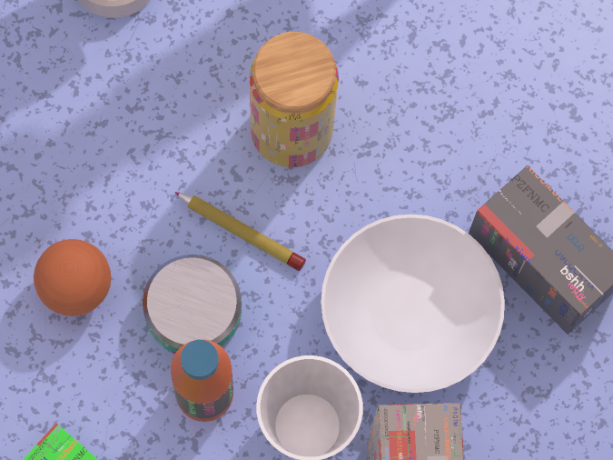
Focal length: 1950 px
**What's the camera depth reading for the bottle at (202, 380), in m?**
~1.56 metres

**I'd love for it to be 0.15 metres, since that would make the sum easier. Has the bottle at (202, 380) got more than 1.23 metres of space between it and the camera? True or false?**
true

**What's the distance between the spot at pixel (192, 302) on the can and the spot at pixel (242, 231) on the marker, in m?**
~0.09 metres

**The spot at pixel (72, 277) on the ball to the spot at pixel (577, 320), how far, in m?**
~0.43 metres

